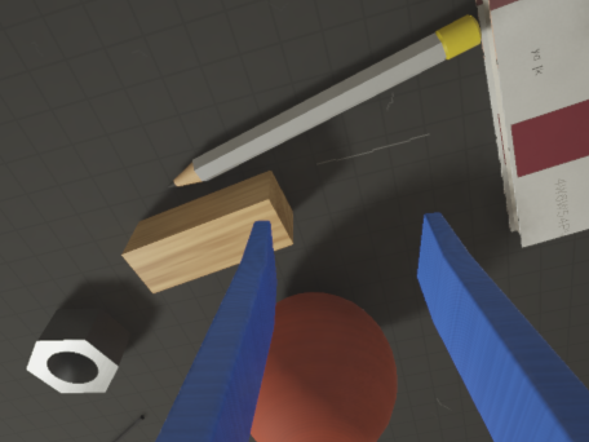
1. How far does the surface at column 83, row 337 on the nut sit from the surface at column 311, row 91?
15 centimeters
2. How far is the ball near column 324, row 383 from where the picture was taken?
16 centimeters
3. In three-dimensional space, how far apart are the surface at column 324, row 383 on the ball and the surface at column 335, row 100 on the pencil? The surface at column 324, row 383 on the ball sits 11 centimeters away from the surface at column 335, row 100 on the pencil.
11 centimeters
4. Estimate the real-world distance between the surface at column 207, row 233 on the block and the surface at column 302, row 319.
6 centimeters
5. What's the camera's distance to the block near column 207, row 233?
18 centimeters
